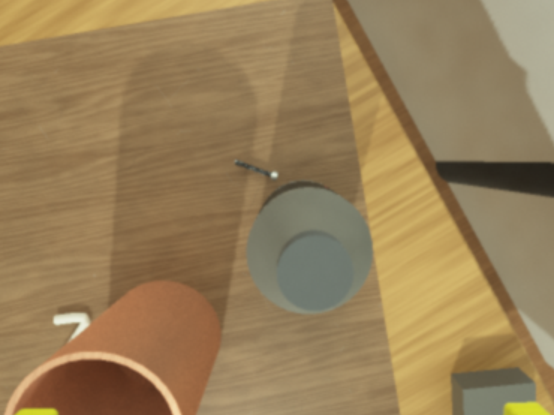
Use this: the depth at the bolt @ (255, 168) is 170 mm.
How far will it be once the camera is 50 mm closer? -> 120 mm
